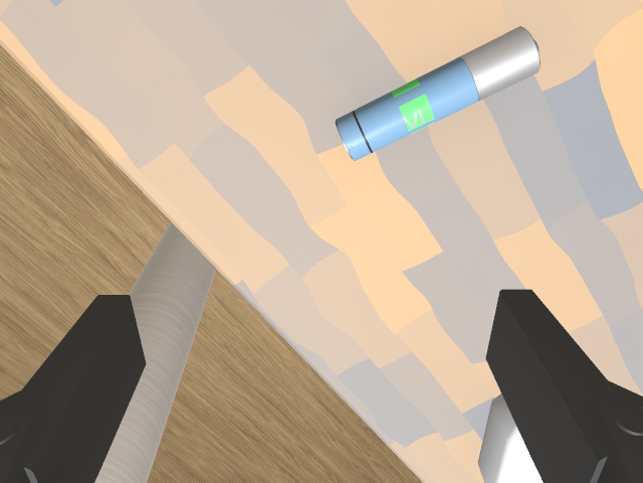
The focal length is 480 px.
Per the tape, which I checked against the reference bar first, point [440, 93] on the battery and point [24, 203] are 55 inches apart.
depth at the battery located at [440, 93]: 4.6 inches
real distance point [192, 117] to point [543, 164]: 4 inches
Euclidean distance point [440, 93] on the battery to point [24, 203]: 55 inches
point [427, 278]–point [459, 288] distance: 0.5 inches
